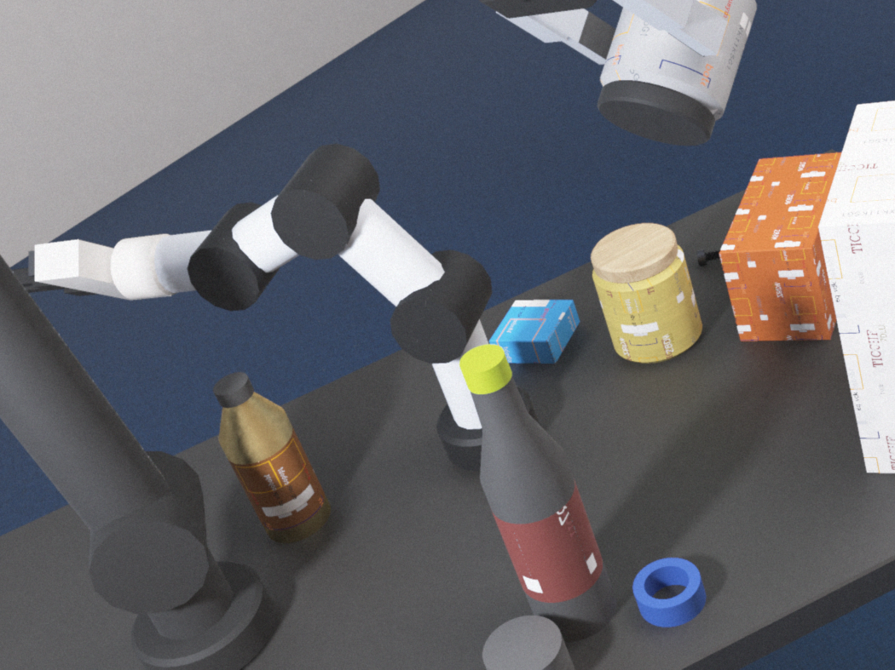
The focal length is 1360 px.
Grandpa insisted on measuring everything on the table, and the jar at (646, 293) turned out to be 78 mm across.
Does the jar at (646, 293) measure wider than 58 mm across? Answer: yep
